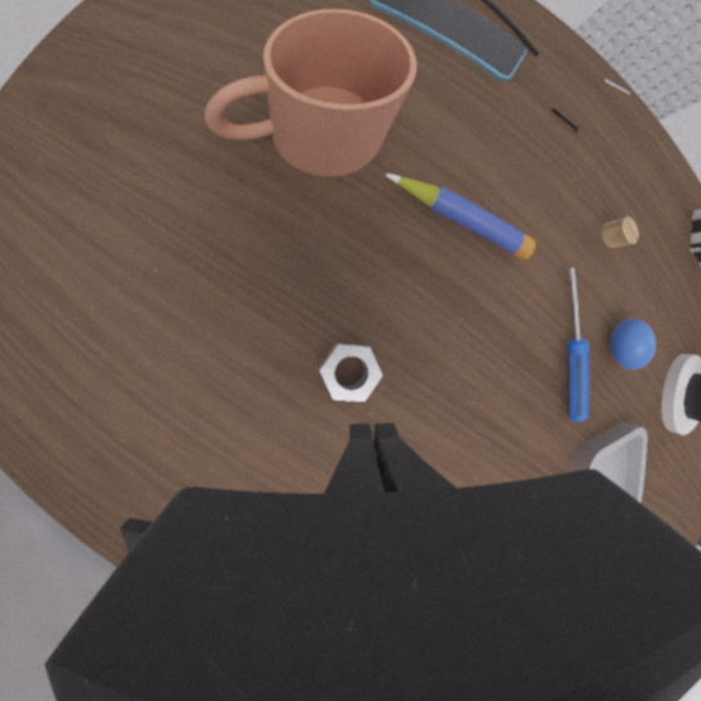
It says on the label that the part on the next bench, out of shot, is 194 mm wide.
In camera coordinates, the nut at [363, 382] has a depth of 212 mm.
